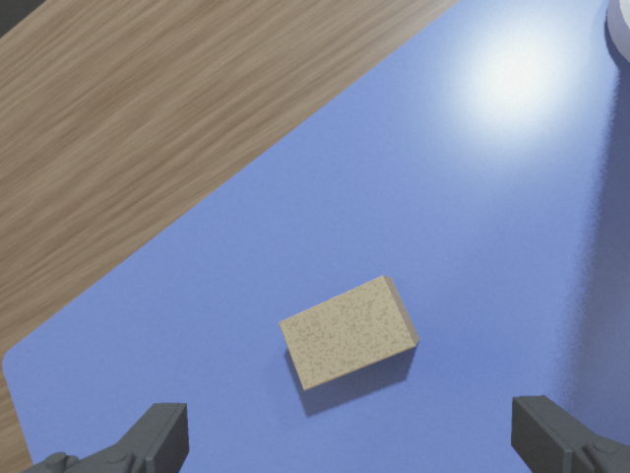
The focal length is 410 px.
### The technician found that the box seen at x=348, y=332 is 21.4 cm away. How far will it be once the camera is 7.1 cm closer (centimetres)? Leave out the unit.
14.3

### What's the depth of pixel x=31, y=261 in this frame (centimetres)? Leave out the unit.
34.3

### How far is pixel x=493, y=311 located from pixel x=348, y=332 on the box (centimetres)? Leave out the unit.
8.4

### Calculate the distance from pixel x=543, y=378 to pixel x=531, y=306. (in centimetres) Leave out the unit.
3.8

